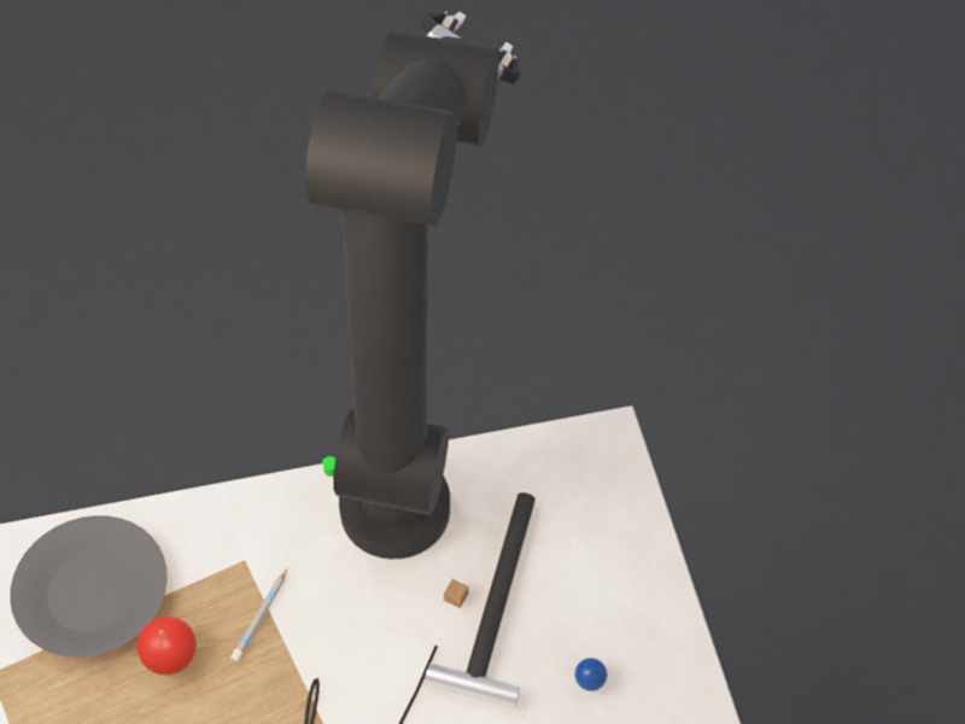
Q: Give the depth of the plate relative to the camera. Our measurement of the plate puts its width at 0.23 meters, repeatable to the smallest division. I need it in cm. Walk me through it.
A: Real span = 23.0 cm (as stated)
Edge pixels: (31, 642), (144, 529)
Span in the image = sqrt((144 - 31)^2 + (642 - 529)^2) = 160 px
Focal length: about 1440 px
Depth = focal length * real span / span in the image = 1440 * 23.0 / 160 = 207.0 cm
